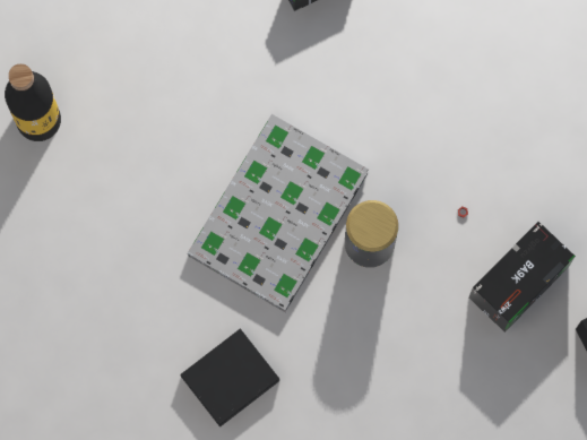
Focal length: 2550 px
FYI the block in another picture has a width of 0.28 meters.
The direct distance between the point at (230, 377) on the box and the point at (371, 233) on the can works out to 0.26 meters.
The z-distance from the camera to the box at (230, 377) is 3.27 meters.
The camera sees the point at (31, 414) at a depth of 3.28 meters.
